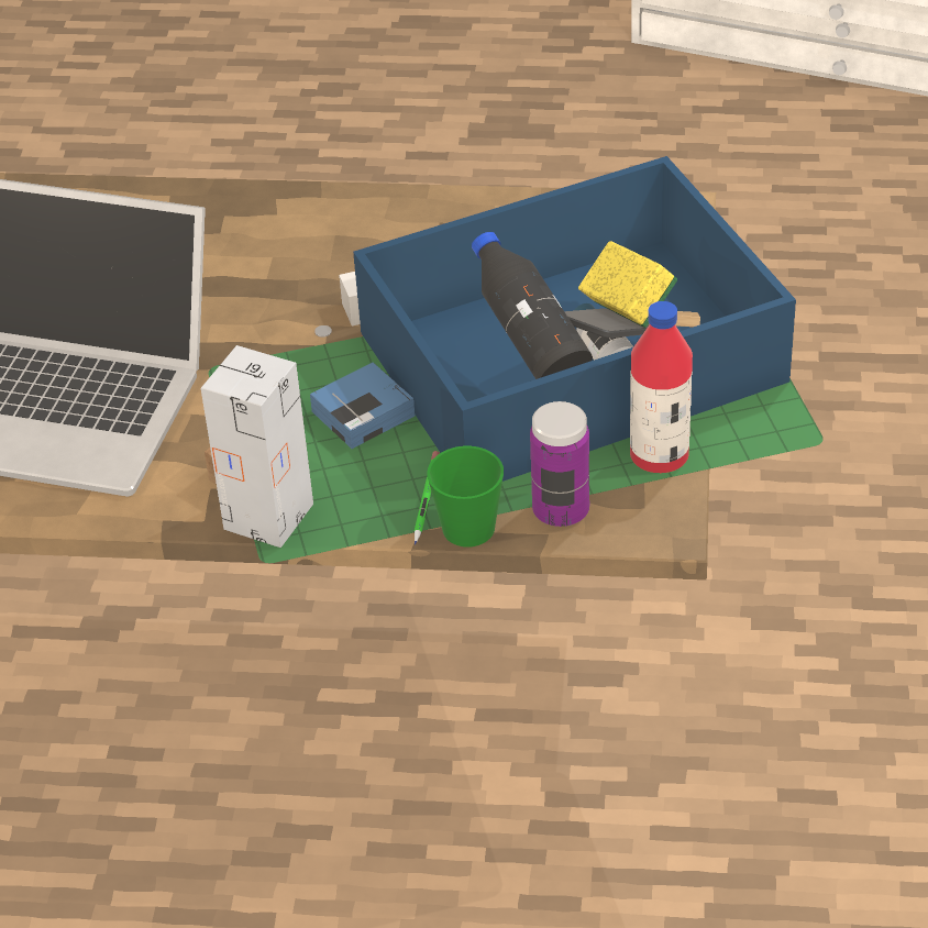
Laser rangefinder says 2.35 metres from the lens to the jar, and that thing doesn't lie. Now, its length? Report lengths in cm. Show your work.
Distance = 235.0 cm (given)
Edges: (559, 401), (559, 526)
Size in the image = 526 - 401 = 125 px
Focal length ~ 2250 px
Physical size = distance * size in the image / focal length = 235.0 * 125 / 2250 = 13.1 cm
